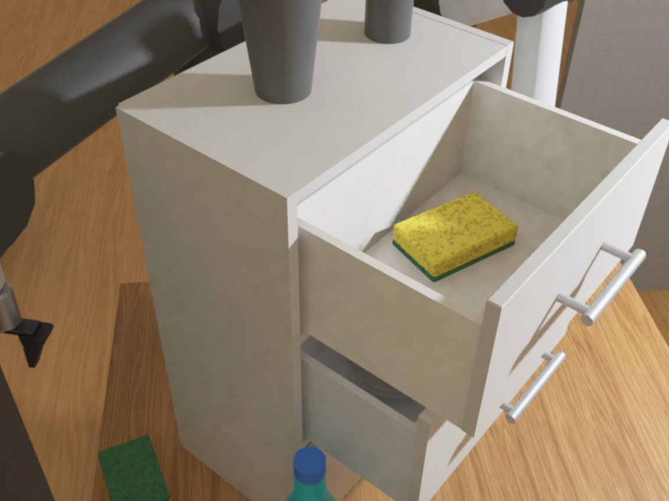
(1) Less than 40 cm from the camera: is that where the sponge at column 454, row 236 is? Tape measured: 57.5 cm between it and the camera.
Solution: no
